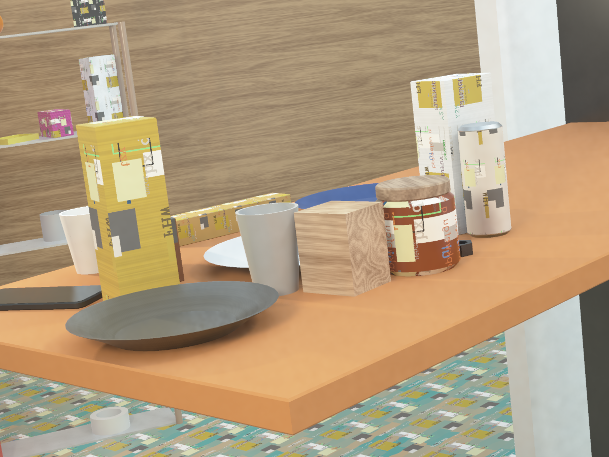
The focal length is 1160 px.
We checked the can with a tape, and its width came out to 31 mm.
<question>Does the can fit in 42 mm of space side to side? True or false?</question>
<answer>True</answer>
